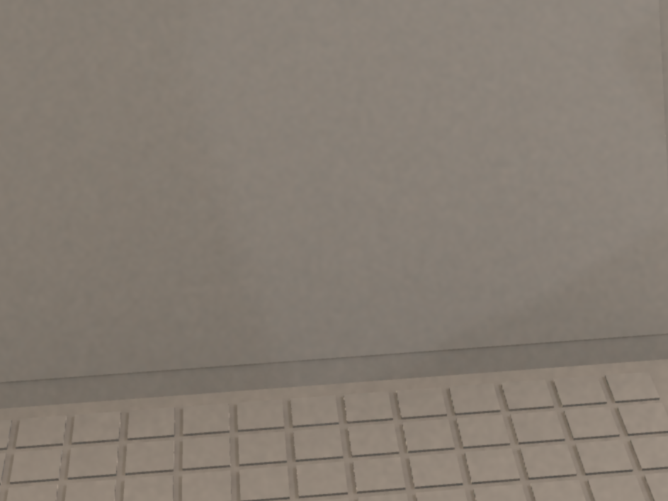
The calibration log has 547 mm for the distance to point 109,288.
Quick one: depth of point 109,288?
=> 547 mm.
